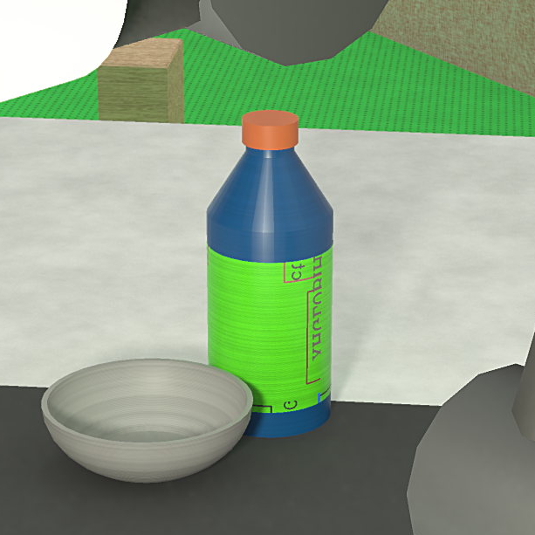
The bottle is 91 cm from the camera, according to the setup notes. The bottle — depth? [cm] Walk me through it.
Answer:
Depth: about 91.0 cm (your figure)
No estimate is needed, so the answer is 91.0 cm.
